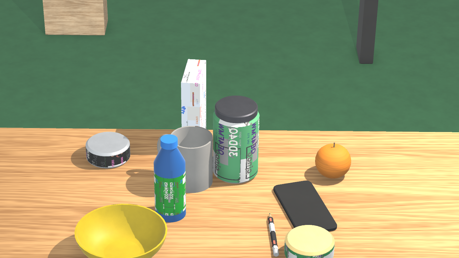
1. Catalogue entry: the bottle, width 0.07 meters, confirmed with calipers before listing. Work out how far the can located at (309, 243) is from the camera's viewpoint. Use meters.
2.49
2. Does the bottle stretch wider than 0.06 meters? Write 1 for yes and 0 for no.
1
